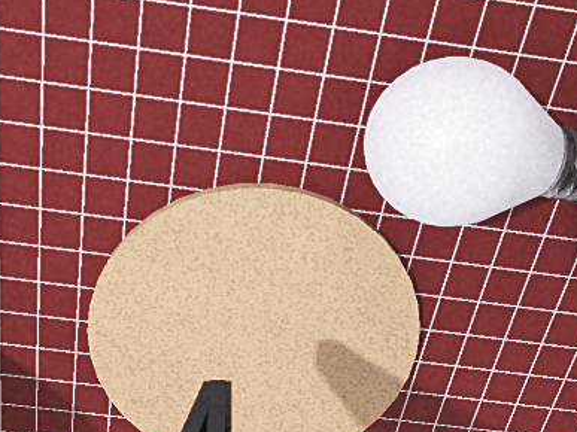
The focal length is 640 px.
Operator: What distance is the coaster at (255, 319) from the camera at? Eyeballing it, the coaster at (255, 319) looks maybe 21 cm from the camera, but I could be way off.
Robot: Around 18.1 cm
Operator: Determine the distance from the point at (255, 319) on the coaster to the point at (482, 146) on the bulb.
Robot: Around 8.2 cm
